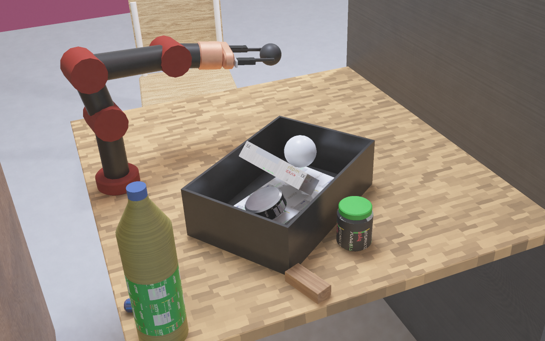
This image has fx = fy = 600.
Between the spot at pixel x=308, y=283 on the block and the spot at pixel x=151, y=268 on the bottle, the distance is 0.323 m.
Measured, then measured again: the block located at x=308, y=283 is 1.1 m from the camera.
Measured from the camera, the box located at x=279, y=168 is 1.254 m away.
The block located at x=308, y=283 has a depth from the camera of 1.1 m.
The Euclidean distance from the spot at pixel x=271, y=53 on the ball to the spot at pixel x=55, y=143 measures 2.142 m.
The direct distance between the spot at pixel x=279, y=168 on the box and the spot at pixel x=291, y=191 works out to 0.095 m.
